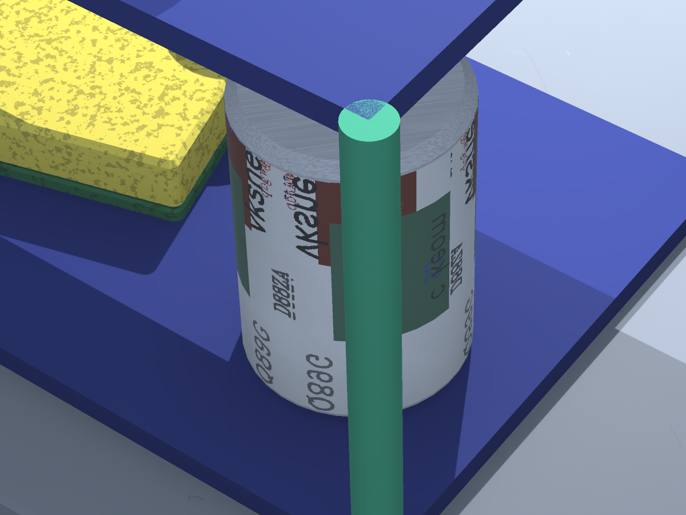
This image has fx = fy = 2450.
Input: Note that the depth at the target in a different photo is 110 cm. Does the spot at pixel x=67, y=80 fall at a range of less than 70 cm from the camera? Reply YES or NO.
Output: NO
